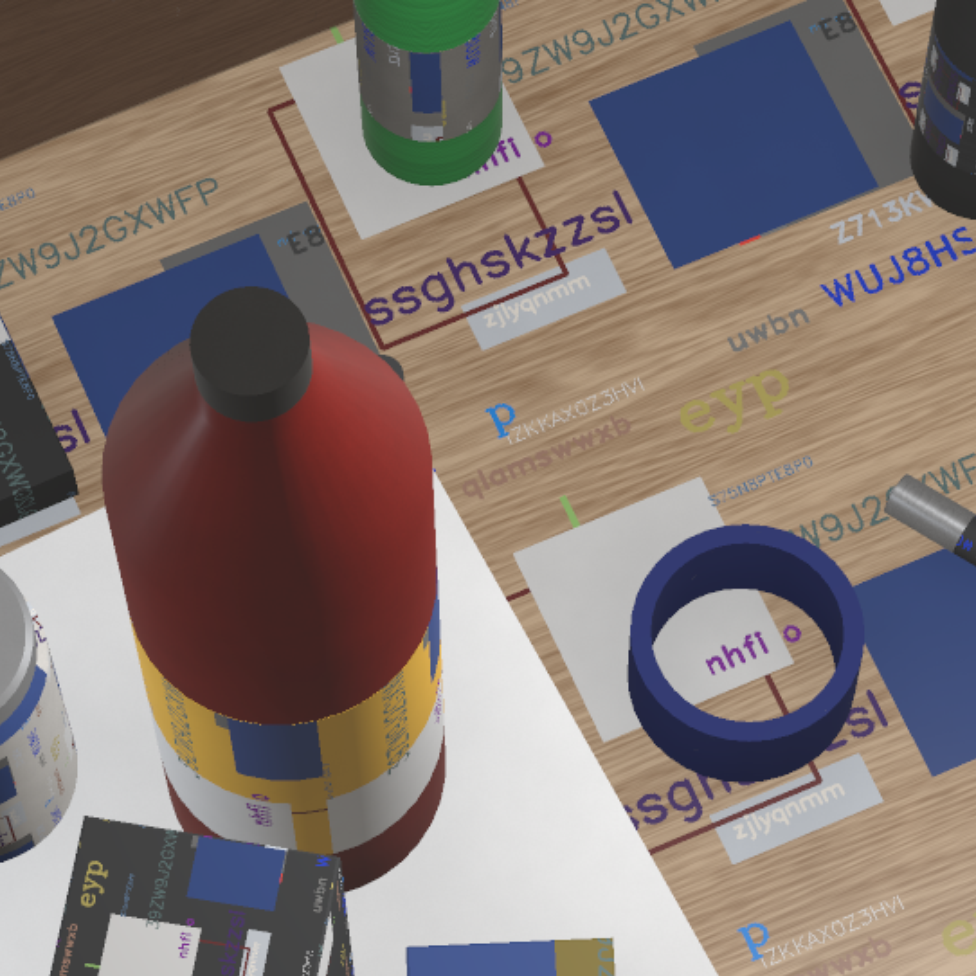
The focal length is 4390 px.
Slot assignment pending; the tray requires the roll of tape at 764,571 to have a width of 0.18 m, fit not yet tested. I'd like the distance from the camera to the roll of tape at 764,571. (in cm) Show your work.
True size ~ 9.0 cm
Edges: (630, 640), (859, 666)
Apparent size = sqrt((859 - 630)**2 + (666 - 640)**2) = 230 px
Distance from the camera = focal length * true size / apparent size = 4390 * 9.0 / 230 = 171.8 cm
